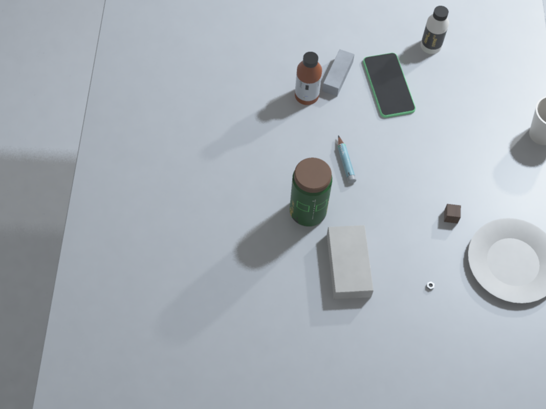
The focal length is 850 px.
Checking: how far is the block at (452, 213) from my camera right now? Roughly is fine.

Around 1.6 metres.

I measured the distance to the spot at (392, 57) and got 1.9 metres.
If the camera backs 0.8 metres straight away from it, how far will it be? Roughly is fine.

2.7 metres.

